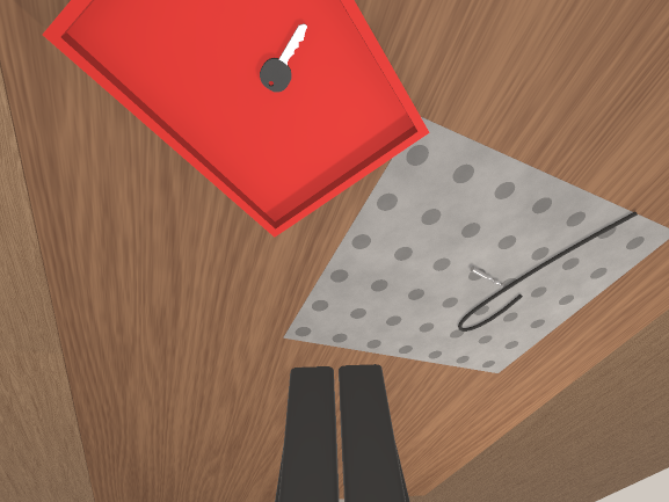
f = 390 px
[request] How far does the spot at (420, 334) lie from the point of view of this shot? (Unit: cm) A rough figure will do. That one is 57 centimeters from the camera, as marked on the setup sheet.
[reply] 57
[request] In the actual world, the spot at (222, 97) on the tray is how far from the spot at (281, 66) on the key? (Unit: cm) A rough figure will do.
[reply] 5
